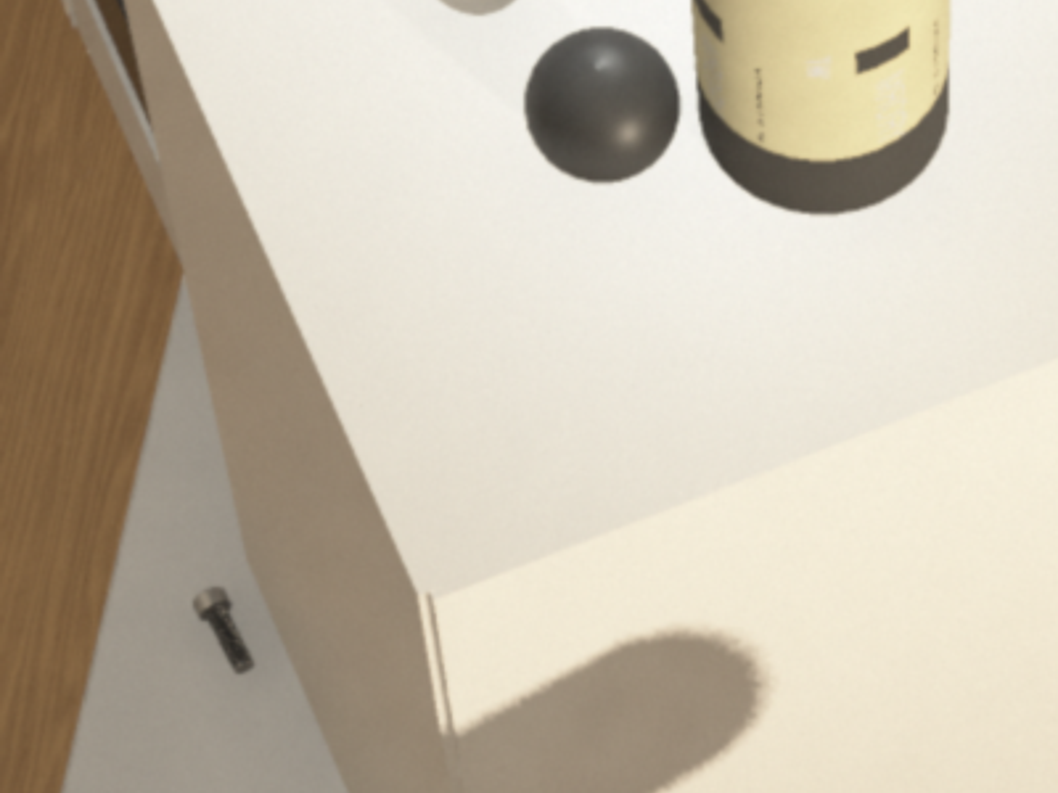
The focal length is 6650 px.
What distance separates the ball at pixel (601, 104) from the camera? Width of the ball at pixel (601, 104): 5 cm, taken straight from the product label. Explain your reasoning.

True size = 5.0 cm (from the question)
Edges: (525, 105), (678, 105)
Size in the image = 678 − 525 = 153 px
Distance from the camera = focal length × true size ÷ size in the image = 6650 × 5.0 ÷ 153 = 217.3 cm
